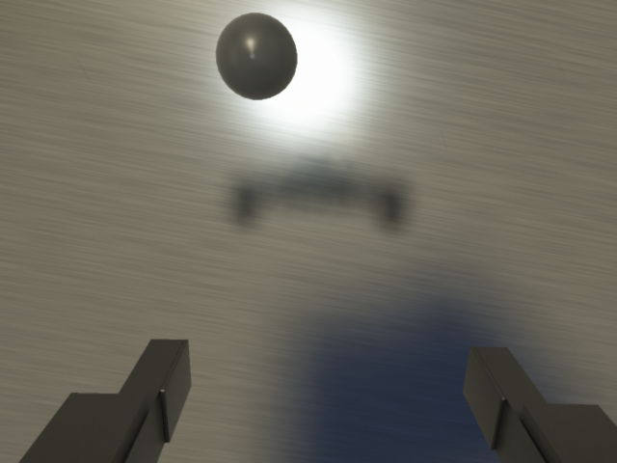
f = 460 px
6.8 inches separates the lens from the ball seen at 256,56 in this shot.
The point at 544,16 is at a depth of 7.8 inches.
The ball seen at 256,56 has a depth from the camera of 6.8 inches.
